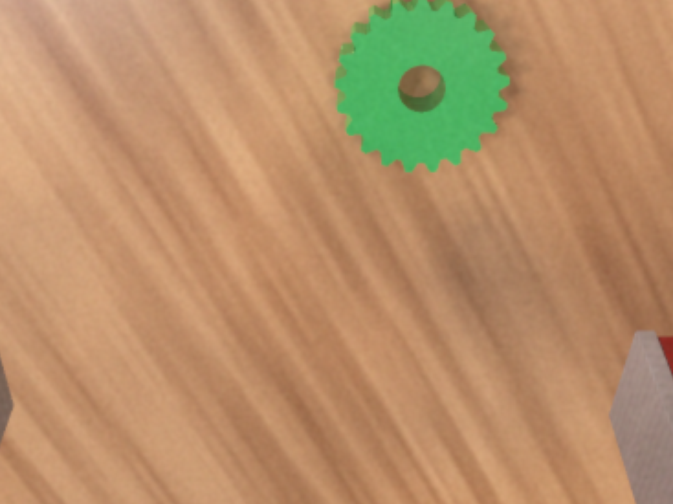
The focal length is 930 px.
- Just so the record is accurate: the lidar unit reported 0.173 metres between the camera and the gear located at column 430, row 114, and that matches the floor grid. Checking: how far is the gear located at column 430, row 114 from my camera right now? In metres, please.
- 0.173 metres
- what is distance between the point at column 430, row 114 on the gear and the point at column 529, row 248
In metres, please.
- 0.041 metres
